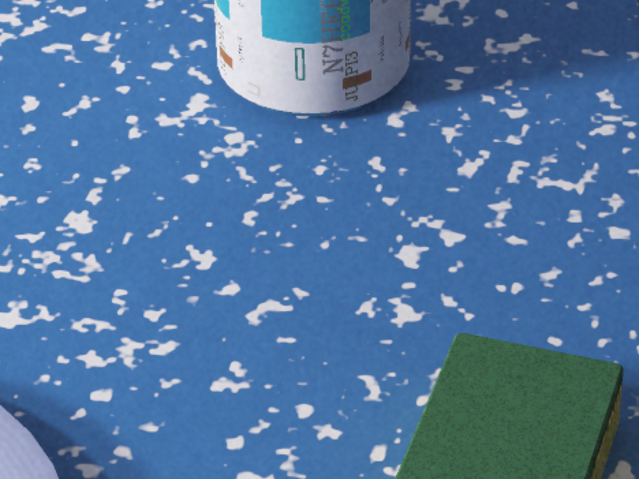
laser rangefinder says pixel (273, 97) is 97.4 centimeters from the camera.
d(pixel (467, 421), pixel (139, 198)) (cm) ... 20.7
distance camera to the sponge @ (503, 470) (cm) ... 77.8
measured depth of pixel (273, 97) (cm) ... 97.4
